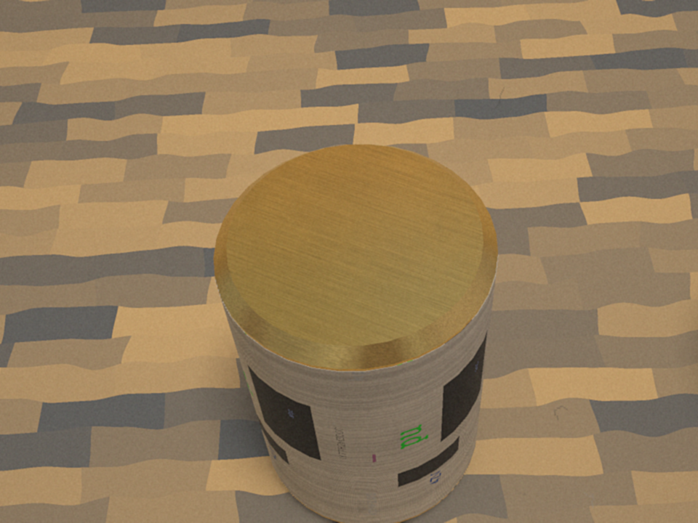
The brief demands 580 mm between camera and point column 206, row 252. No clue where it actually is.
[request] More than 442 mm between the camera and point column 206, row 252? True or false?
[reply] False.
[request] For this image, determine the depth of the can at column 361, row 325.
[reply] I'd say 212 mm.
